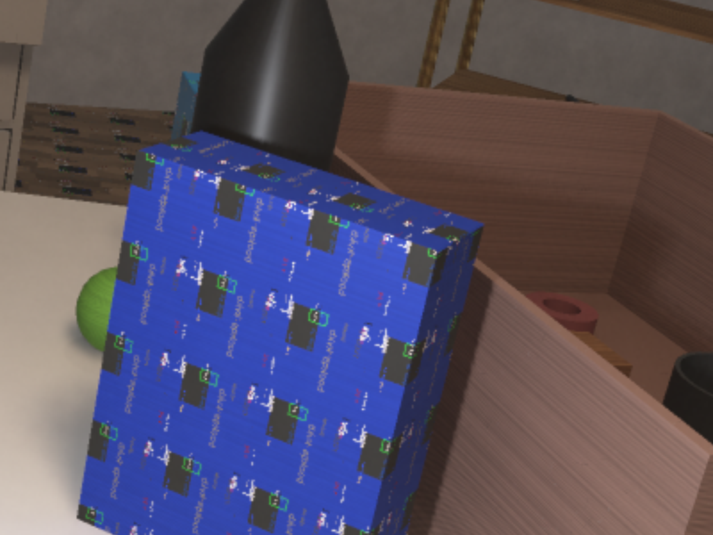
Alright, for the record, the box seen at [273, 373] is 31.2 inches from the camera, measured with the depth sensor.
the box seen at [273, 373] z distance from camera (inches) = 31.2
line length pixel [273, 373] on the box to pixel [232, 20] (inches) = 9.7
